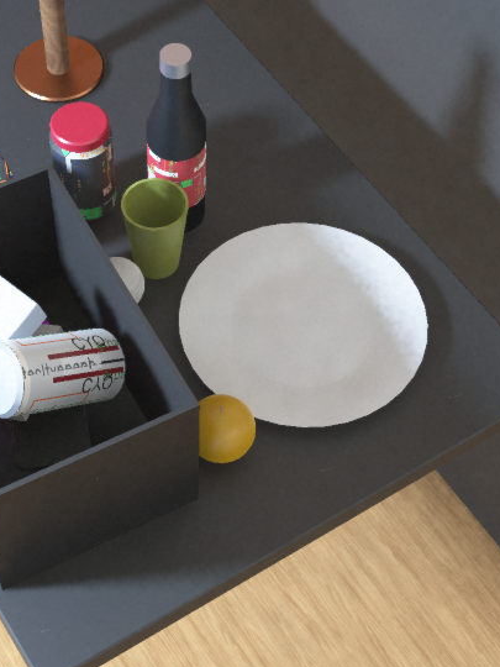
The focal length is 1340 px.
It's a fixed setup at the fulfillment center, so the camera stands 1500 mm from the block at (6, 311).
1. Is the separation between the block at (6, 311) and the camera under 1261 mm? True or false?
false
